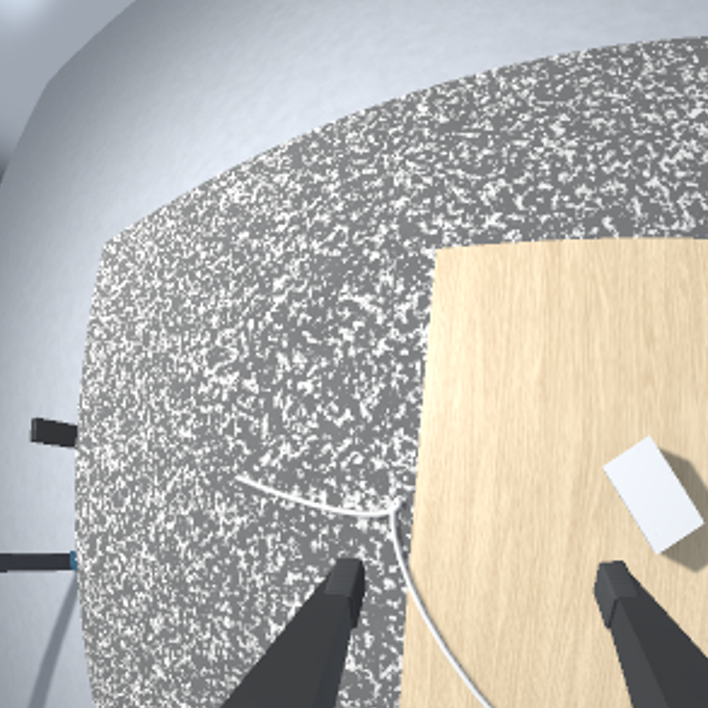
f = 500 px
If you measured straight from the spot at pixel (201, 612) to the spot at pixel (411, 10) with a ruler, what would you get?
About 1919 mm apart.

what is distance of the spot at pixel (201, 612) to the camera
Maybe 467 mm.

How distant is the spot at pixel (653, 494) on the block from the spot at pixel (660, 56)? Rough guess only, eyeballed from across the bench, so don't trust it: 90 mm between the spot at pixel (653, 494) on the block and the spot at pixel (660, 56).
~442 mm

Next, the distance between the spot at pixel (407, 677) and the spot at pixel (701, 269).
Roughly 409 mm.

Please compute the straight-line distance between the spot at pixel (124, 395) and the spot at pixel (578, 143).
About 604 mm apart.

